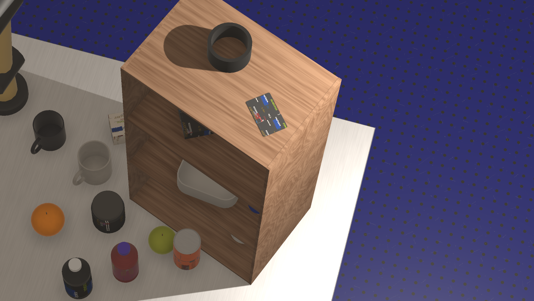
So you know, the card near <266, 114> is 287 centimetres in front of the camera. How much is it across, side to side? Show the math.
Depth ≈ 287.0 cm (your figure)
Endpoints: (255, 120), (277, 108)
Size in the image = √((277 − 255)² + (120 − 108)²) = 25 px
Focal length ≈ 1420 px
True size = depth × size in the image ÷ focal length = 287.0 × 25 ÷ 1420 = 5.1 cm
